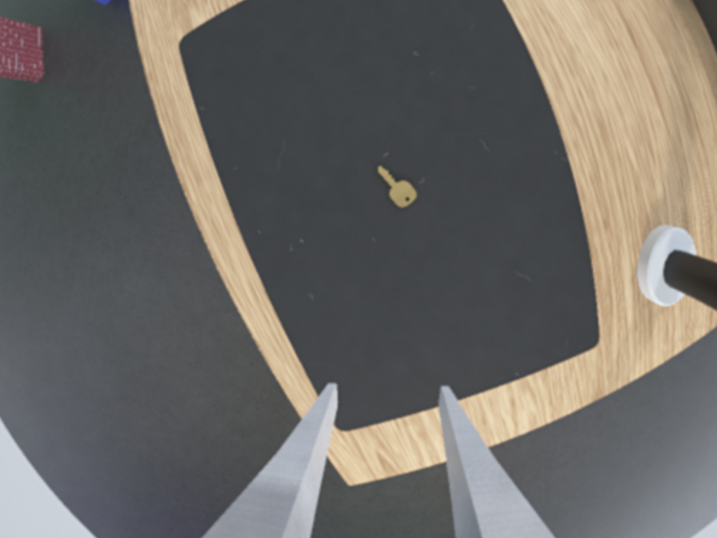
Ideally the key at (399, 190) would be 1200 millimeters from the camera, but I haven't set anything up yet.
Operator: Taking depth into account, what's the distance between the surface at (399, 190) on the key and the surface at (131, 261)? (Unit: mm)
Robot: 1281
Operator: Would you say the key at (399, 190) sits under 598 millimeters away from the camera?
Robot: yes
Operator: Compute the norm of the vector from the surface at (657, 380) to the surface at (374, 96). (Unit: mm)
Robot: 1716
